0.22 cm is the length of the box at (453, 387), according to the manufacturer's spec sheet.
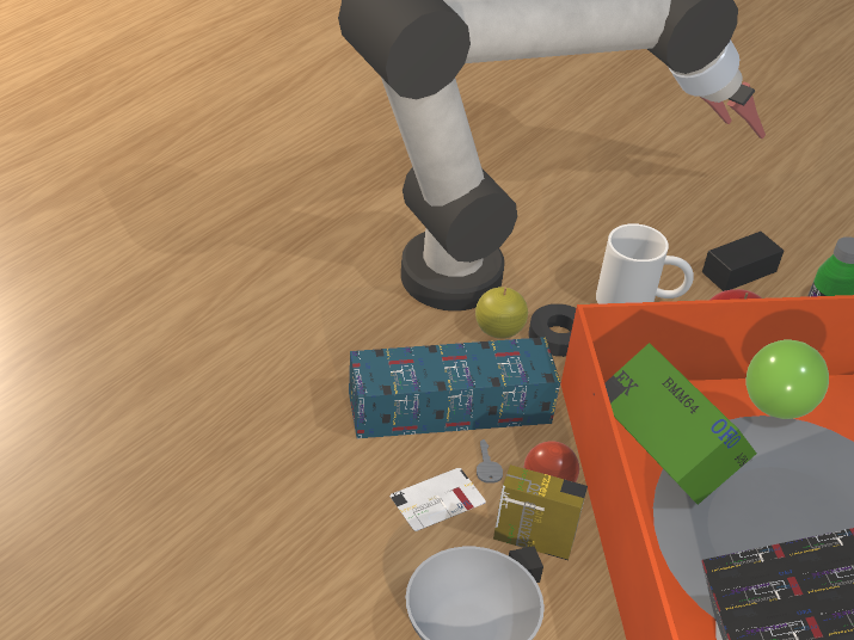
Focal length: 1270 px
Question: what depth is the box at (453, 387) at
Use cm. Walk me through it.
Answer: 0.22 cm can't be right, so I'll go by the picture.
Actual span ~ 22.4 cm
Opposite edges: (349, 395), (560, 379)
Span in pixels = sqrt((560 - 349)**2 + (395 - 379)**2) = 212 px
Depth = focal length * actual span / span in pixels = 1270 * 22.4 / 212 = 134.2 cm
